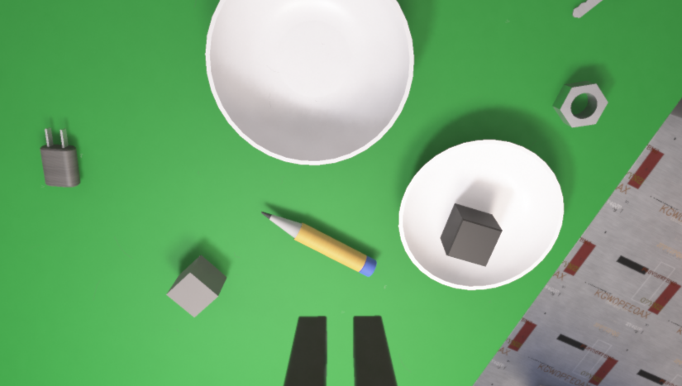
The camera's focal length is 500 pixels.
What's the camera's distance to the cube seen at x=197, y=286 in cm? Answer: I'd estimate 43.9 centimeters.
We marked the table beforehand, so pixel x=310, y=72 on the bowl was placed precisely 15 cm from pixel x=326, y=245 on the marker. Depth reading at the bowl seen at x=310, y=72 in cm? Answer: 40.1 centimeters from the camera.
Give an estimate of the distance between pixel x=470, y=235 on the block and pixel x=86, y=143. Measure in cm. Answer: It comes to 33.7 centimeters.
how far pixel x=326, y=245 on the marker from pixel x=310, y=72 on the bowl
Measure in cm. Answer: The answer is 15 centimeters.
